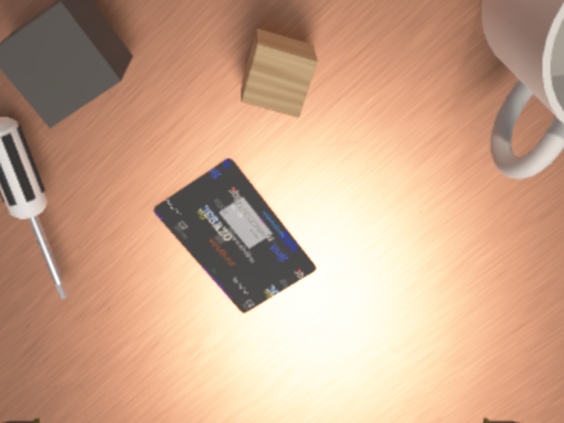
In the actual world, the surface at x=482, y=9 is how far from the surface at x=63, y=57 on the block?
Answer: 0.2 m.
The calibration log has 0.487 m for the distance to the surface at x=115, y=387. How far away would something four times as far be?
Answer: 1.948 m.
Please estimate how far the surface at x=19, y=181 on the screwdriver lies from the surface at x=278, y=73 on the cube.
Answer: 0.144 m.
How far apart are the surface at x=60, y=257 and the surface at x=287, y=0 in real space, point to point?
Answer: 0.191 m.
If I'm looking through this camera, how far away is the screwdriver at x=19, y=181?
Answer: 0.401 m.
